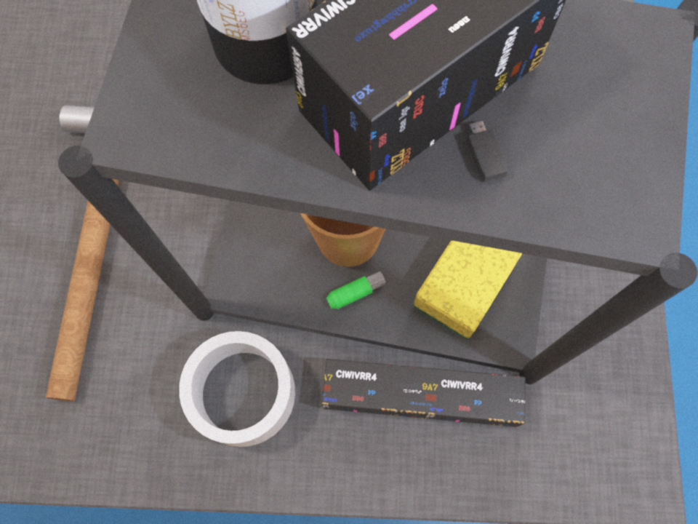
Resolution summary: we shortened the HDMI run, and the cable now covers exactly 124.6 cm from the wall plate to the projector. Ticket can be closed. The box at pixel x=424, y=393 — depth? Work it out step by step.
Physical size ≈ 17.5 cm
Endpoints: (324, 383), (524, 402)
Size in the image = sqrt((524 - 324)^2 + (402 - 383)^2) = 201 px
Focal length ≈ 720 px
Distance from the camera = focal length * physical size / size in the image = 720 * 17.5 / 201 = 62.7 cm
